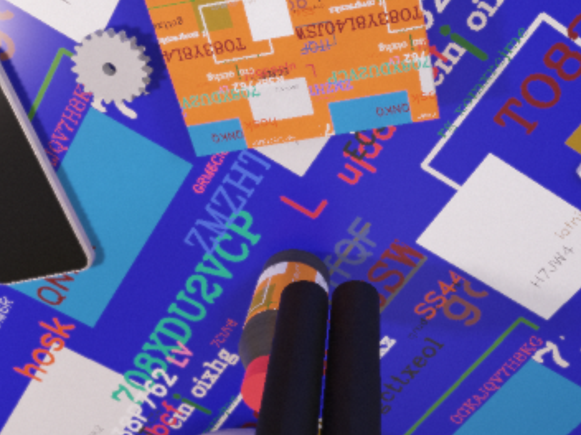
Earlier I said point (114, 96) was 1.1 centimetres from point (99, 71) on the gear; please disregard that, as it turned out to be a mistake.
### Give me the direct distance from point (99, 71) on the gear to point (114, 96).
About 1.6 centimetres.

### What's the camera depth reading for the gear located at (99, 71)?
About 39.5 centimetres.

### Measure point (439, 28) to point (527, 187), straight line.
About 11.7 centimetres.

